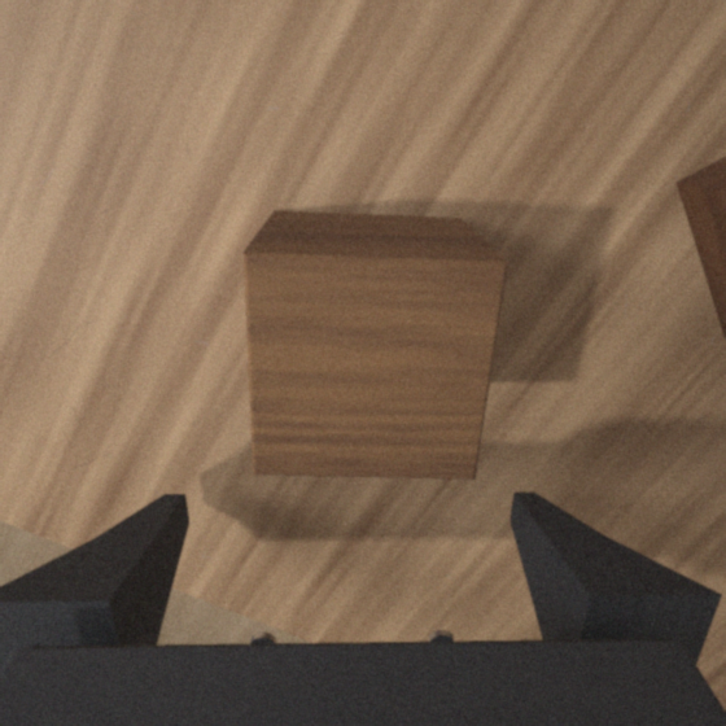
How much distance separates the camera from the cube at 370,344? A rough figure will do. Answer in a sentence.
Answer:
Measured from the camera, the cube at 370,344 is 10 cm away.
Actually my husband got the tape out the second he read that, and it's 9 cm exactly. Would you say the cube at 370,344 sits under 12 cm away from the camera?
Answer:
yep
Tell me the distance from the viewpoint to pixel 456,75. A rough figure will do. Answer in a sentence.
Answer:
Relative to the camera, pixel 456,75 sits at a depth of 11 cm.
